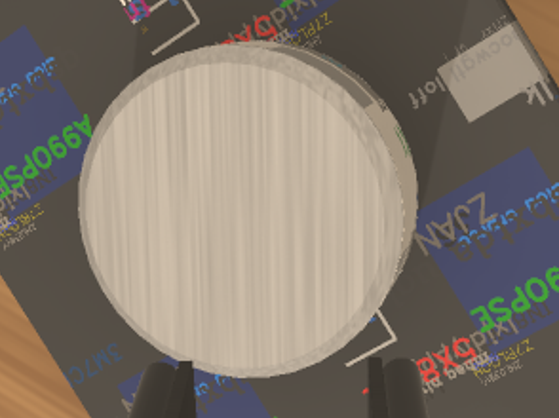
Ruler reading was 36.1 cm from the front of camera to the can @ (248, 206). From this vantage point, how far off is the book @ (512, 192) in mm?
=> approximately 385 mm
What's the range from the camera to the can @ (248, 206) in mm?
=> 361 mm
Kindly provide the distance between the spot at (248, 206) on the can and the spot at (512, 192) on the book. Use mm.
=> approximately 95 mm
